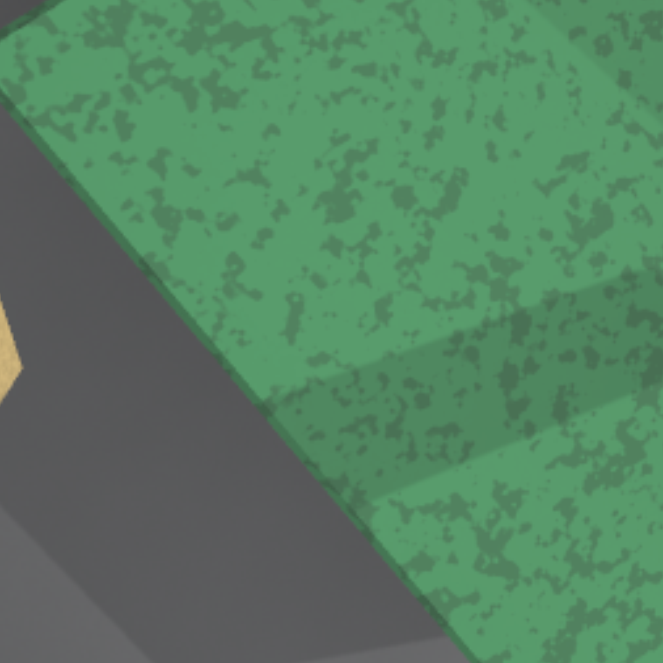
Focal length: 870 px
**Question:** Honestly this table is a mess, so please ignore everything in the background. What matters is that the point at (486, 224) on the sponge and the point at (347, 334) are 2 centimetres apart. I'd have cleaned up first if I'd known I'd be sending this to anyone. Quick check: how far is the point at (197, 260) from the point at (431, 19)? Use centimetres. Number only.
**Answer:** 4

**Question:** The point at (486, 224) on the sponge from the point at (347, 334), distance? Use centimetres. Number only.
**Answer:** 2

